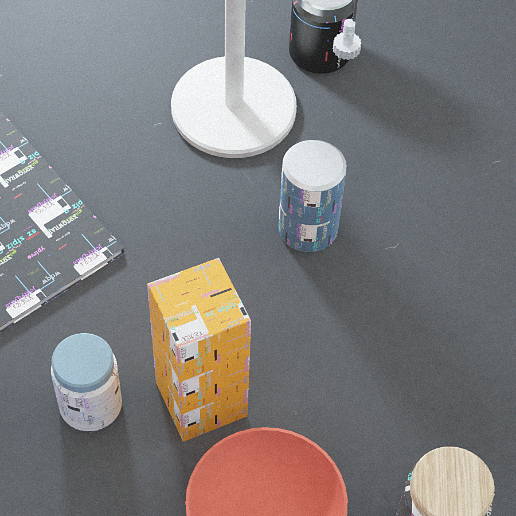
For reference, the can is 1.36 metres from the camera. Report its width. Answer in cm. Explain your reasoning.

Distance = 136.0 cm (from the question)
Edge pixels: (280, 193), (342, 198)
Size in the image = √((342 - 280)² + (198 - 193)²) = 62 px
Focal length ≈ 1310 px
Real size = distance × size in the image / focal length = 136.0 × 62 / 1310 = 6.4 cm
